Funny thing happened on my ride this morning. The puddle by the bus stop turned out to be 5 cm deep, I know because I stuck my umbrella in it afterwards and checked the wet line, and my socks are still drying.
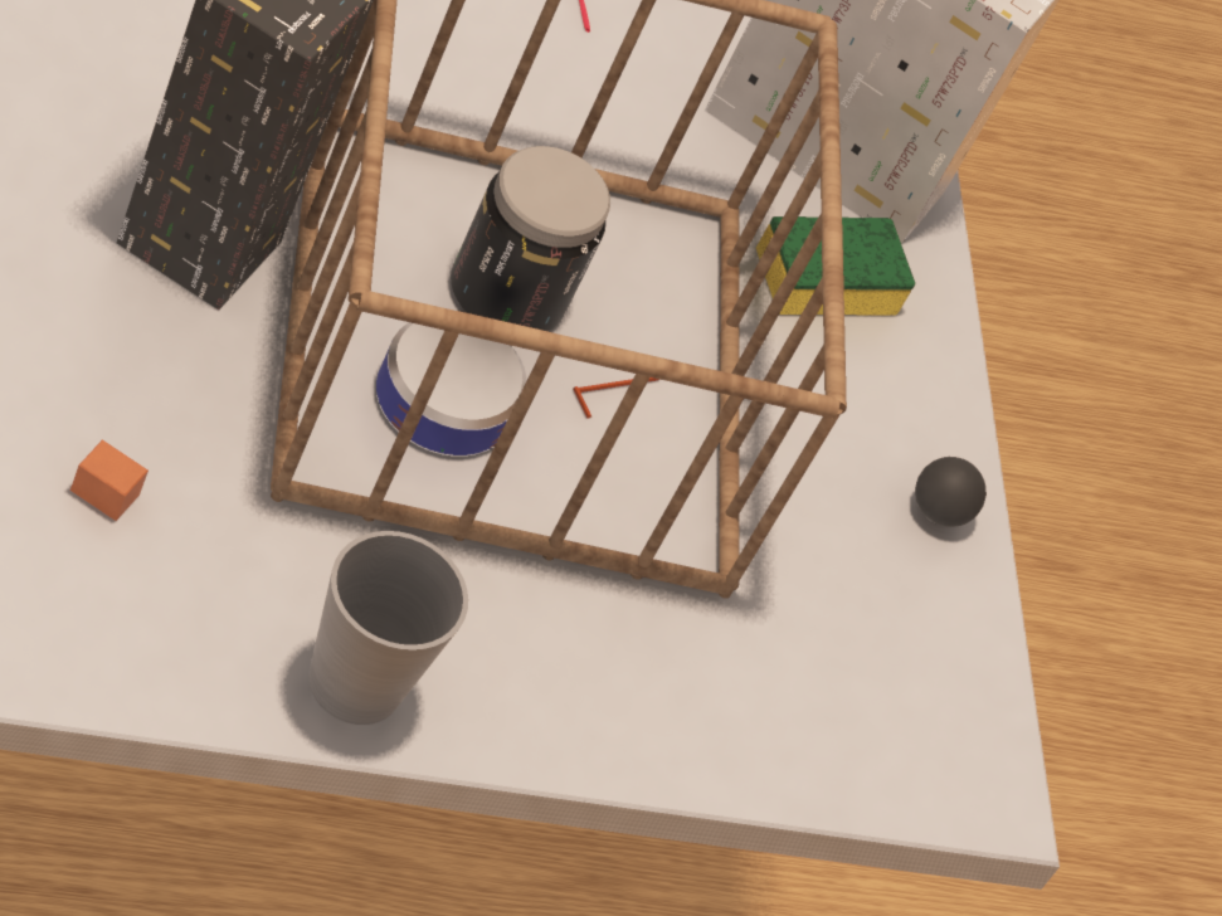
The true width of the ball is 4 cm.
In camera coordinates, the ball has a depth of 208 cm.
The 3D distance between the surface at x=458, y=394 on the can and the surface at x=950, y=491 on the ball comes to 31 cm.
